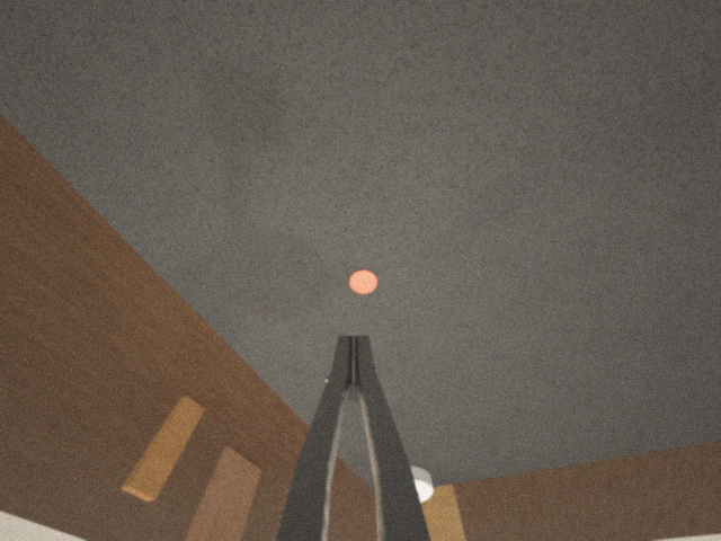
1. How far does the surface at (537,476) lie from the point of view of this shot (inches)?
About 76.9 inches
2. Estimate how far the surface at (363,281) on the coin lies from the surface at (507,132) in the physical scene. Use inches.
About 5.7 inches
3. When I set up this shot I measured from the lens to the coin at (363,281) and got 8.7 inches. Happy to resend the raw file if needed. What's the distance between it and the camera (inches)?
8.7 inches
